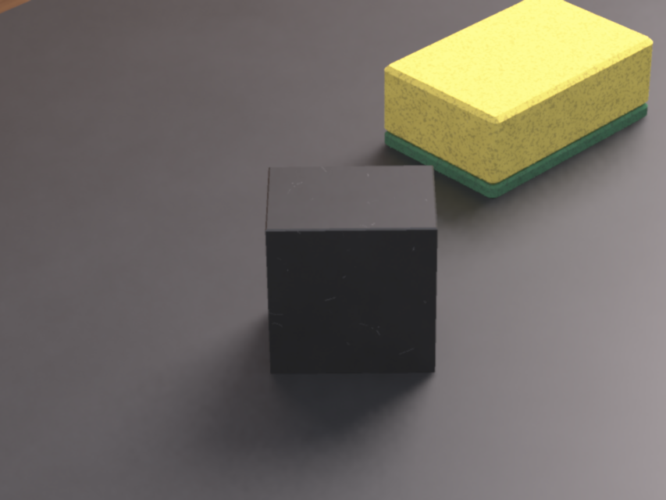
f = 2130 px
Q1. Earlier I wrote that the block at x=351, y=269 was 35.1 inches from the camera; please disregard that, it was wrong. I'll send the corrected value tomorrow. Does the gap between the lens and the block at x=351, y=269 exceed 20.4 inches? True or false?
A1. true

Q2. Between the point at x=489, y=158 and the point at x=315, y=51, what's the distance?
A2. 5.7 inches

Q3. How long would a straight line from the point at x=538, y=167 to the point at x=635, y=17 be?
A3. 5.9 inches

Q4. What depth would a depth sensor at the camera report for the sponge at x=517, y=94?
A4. 33.1 inches

